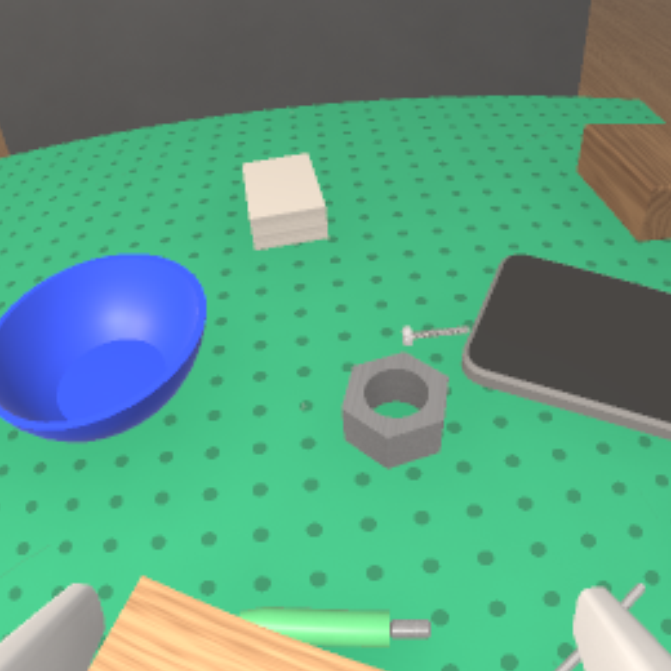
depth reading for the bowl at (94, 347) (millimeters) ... 244
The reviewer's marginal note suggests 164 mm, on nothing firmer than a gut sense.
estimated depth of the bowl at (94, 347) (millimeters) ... 244
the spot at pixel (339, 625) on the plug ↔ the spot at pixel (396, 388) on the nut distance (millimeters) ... 87
